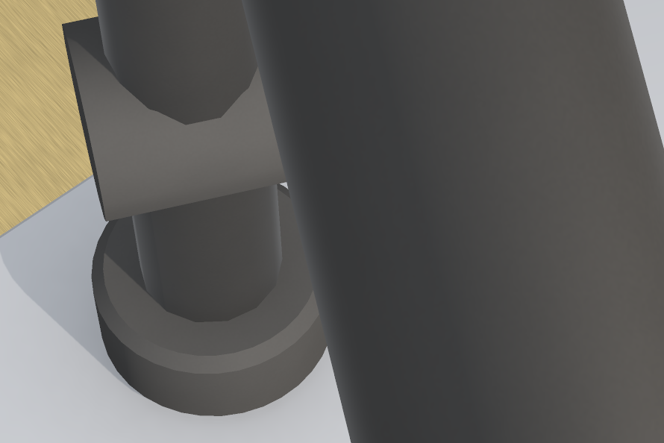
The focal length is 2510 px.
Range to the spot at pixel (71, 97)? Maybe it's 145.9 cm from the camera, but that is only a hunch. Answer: 194.9 cm
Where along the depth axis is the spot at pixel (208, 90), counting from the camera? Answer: 66.5 cm
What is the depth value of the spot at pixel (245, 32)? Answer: 65.7 cm
